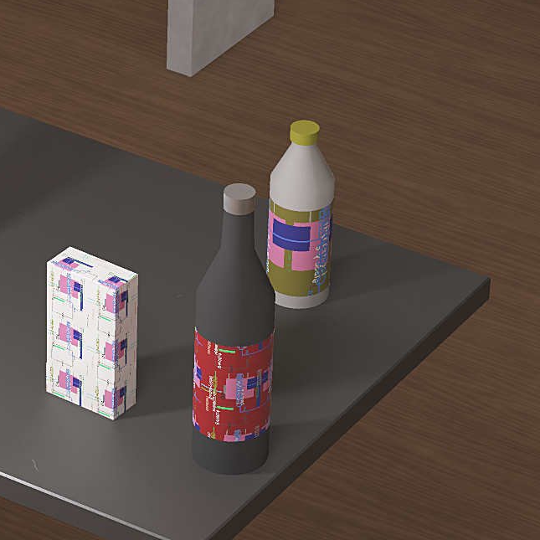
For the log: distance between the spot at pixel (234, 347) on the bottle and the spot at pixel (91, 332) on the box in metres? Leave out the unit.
0.18
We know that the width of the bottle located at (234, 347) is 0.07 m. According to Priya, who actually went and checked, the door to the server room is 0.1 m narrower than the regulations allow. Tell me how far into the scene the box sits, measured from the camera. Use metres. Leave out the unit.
3.33
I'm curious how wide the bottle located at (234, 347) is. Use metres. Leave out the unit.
0.07
